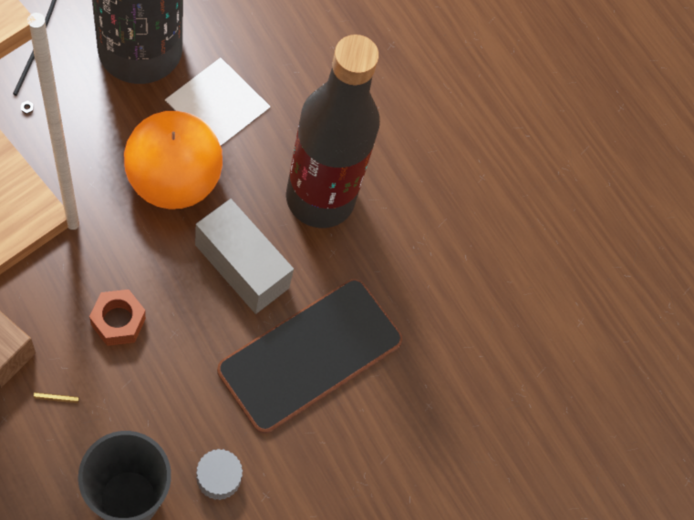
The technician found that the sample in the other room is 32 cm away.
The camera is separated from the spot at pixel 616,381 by 105 cm.
